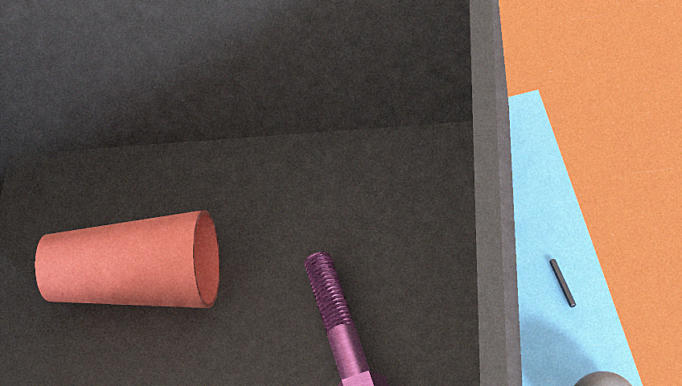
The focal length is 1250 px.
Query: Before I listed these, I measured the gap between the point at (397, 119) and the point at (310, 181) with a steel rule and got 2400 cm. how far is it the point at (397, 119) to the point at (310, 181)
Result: It looks closer to 7.9 cm, so I'd double-check that 2400 cm.
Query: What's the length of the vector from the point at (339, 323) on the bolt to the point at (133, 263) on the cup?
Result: Somewhere around 14.2 cm.
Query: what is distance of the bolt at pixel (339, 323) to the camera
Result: I'd say 81.4 cm.
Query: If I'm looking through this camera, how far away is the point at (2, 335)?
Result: Depth: 88.3 cm.
